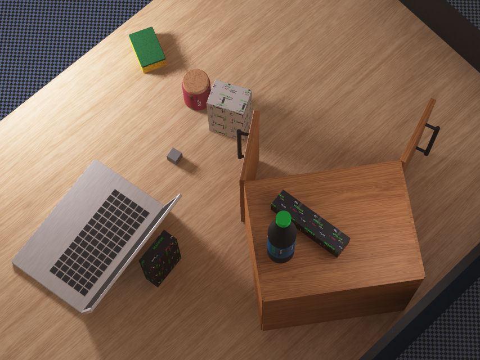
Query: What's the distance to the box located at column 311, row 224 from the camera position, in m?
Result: around 2.17m
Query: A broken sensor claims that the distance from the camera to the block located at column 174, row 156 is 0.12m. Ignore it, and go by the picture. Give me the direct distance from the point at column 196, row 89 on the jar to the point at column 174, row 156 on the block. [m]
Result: around 0.18m
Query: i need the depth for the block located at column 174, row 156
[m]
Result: around 2.57m
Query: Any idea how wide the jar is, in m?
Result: around 0.07m
